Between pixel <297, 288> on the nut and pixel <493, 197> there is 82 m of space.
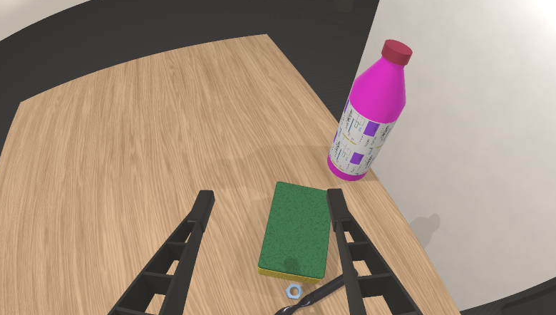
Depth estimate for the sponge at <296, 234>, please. 0.268 m
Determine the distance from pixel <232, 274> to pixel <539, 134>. 0.605 m
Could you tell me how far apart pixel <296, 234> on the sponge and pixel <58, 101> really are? 0.556 m
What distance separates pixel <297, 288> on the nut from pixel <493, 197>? It looks closer to 0.545 m, so I'd double-check that 82 m.
